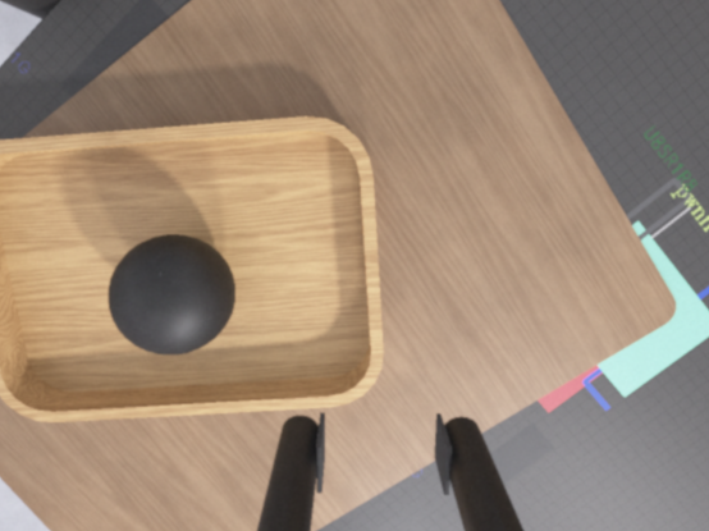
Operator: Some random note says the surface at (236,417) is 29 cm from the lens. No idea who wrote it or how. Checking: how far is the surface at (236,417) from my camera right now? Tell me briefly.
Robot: Roughly 32 cm.
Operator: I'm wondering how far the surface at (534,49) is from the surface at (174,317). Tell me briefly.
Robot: My estimate is 24.4 cm.
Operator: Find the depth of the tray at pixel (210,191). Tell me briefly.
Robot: Somewhere near 28.1 cm.
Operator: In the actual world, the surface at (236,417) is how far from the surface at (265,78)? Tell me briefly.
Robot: I get 21.8 cm.
